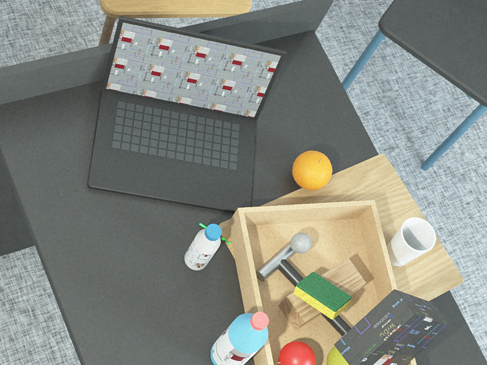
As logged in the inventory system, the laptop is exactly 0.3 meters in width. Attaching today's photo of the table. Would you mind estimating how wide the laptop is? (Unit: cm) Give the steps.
True size = 30.0 cm, as given
There's nothing to calculate: the width is 30.0 cm.
